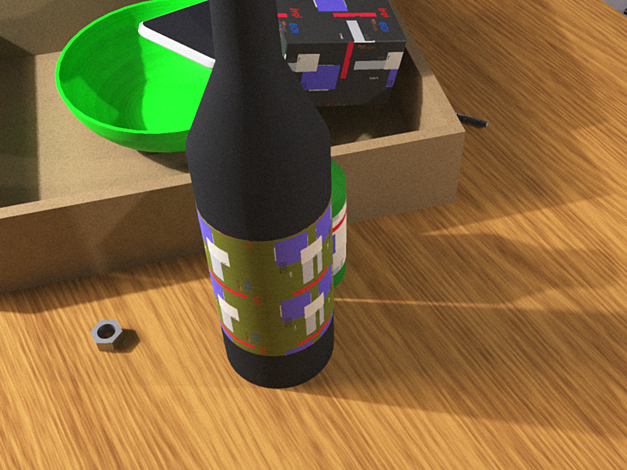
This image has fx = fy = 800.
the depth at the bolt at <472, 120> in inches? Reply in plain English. Measured from the camera, the bolt at <472, 120> is 27.6in away.
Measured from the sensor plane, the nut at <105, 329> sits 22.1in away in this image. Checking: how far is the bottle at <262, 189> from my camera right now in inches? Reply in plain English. The bottle at <262, 189> is at a depth of 15.4in.
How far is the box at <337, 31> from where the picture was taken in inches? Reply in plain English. Relative to the camera, the box at <337, 31> sits at a depth of 23.7in.
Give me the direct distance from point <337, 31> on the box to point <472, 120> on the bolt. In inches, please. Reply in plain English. The Euclidean distance from point <337, 31> on the box to point <472, 120> on the bolt measures 6.4in.
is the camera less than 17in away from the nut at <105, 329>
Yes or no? no
